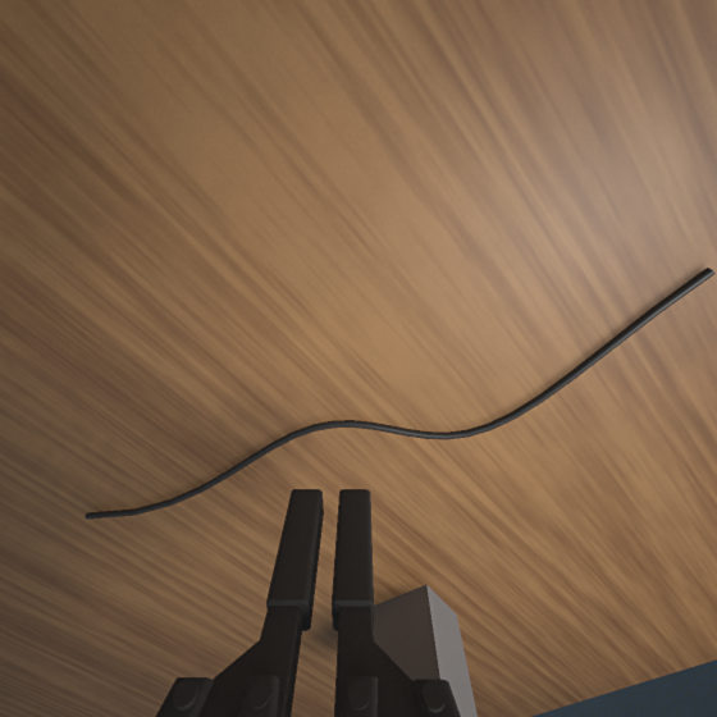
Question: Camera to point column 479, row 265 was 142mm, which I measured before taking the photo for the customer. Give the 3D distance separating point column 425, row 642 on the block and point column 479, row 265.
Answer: 210mm

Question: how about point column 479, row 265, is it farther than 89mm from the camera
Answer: yes

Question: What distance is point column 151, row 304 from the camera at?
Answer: 153mm

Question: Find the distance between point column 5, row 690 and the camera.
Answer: 311mm

